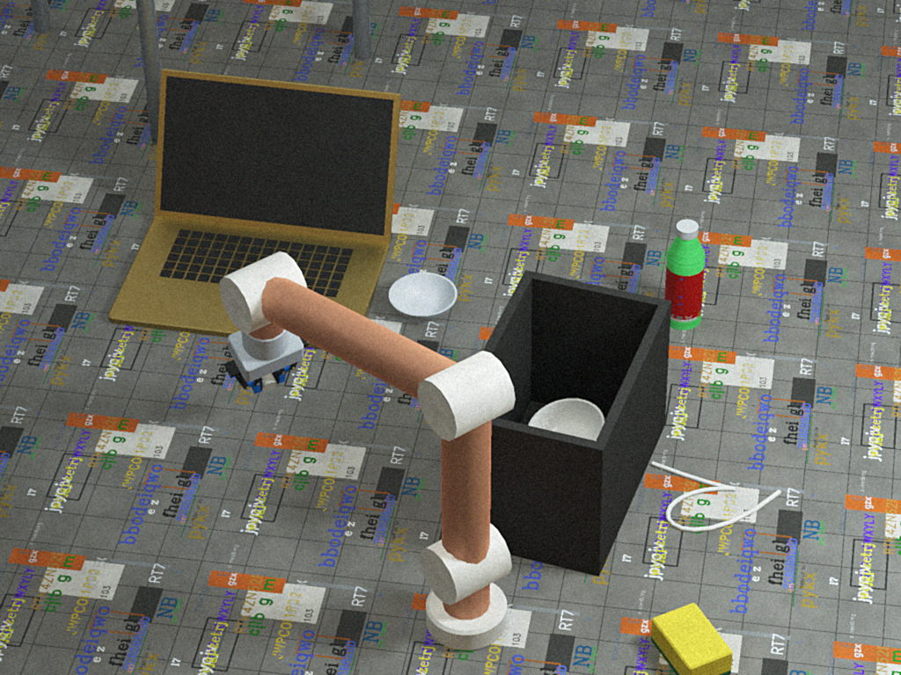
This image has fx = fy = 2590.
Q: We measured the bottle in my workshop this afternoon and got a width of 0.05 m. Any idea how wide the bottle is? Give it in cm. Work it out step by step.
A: Physical size = 5.0 cm, as given
Answer: 5.0 cm
